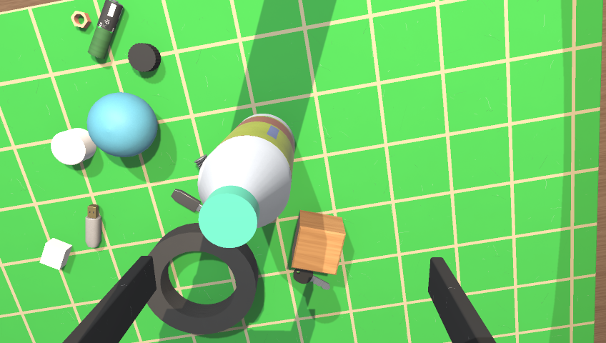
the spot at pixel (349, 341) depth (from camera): 45 cm
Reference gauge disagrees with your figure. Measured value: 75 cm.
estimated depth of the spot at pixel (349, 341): 75 cm
